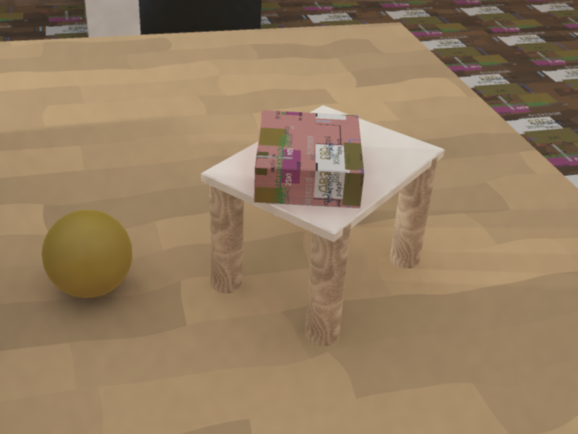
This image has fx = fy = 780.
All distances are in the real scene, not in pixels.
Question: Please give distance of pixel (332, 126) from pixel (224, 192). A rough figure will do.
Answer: approx. 4 inches

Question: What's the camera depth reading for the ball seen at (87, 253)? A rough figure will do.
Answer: approx. 22 inches

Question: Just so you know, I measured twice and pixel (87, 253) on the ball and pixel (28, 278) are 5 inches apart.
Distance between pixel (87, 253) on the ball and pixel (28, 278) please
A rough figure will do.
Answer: 5 inches

